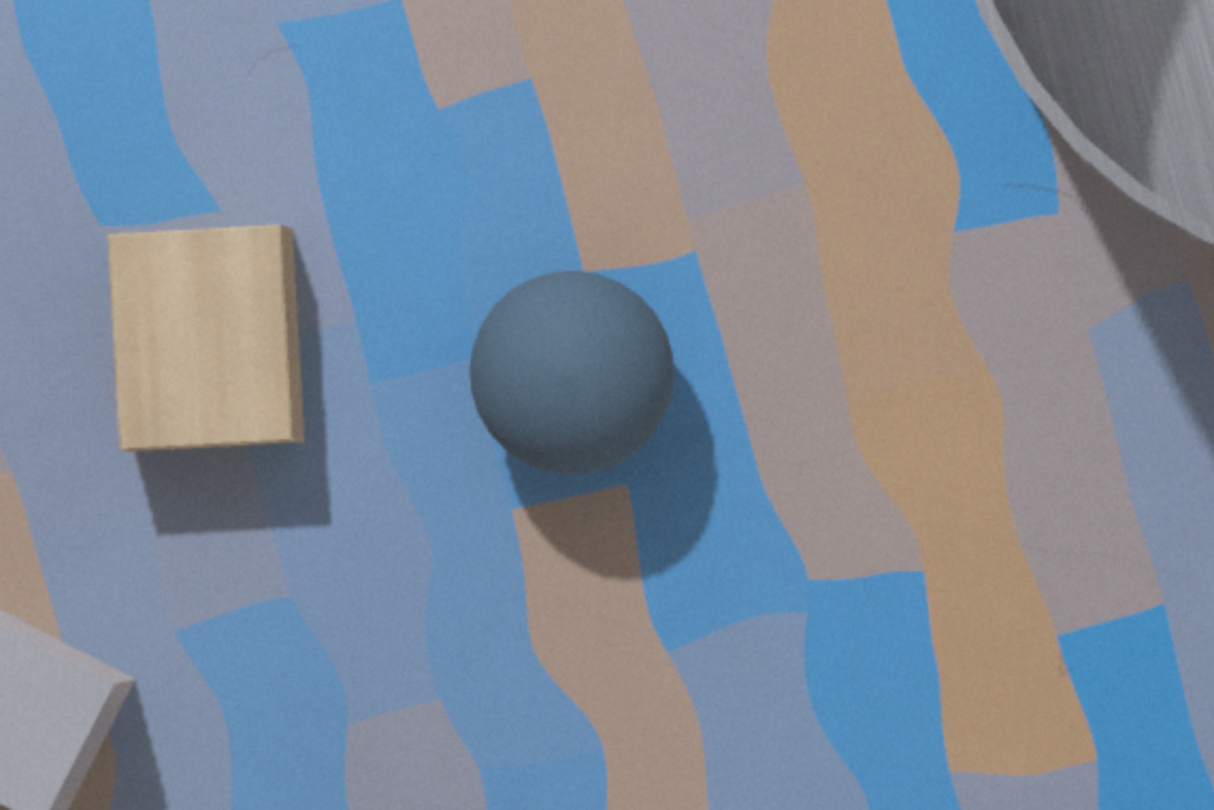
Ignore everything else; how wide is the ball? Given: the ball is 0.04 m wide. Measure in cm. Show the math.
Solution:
True size = 4.0 cm (your figure)
So the width is 4.0 cm.
